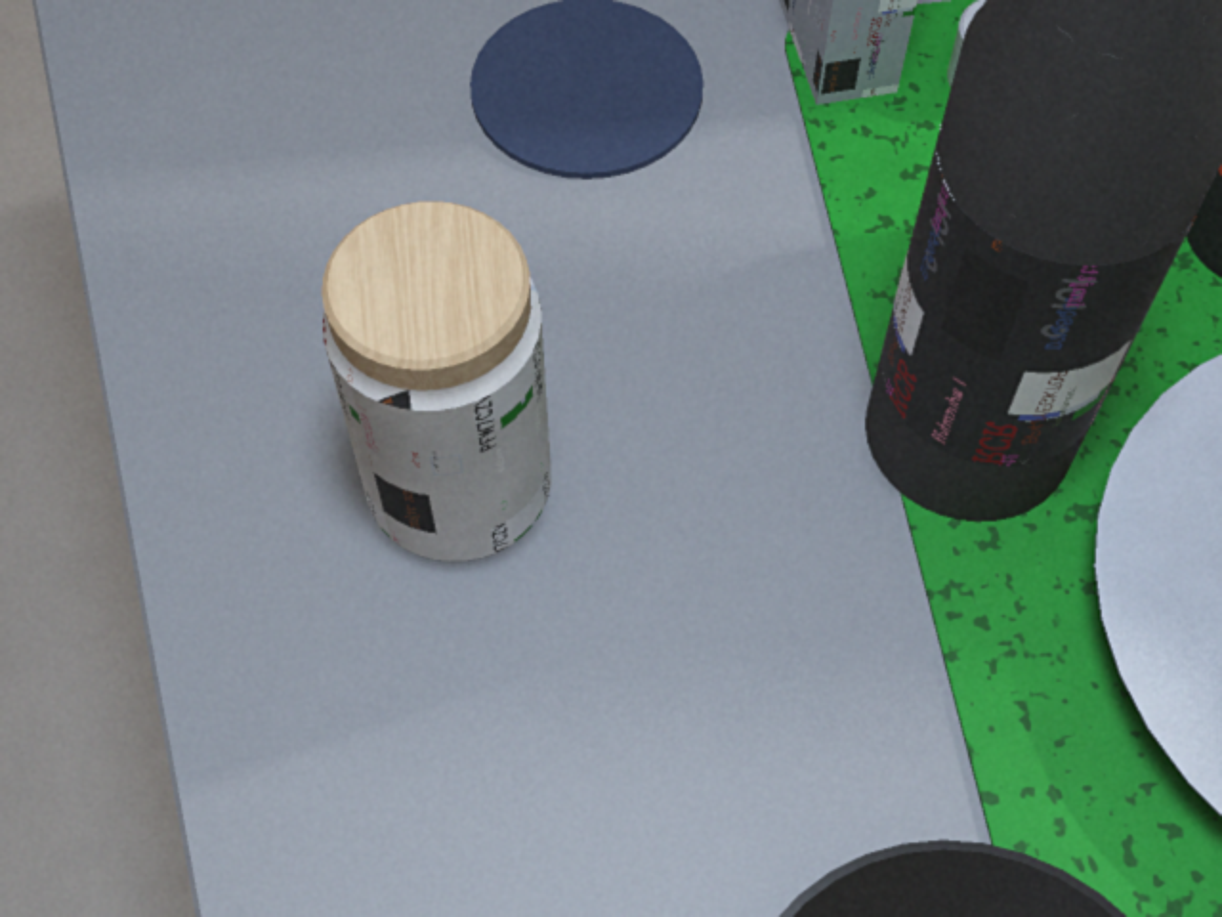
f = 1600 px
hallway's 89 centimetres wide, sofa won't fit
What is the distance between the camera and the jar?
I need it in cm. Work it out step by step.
Physical span ≈ 6.4 cm
Opposite edges: (336, 388), (545, 374)
Span in pixels = √((545 - 336)² + (388 - 374)²) = 209 px
Distance from the camera = focal length × physical span / span in pixels = 1600 × 6.4 / 209 = 49.0 cm
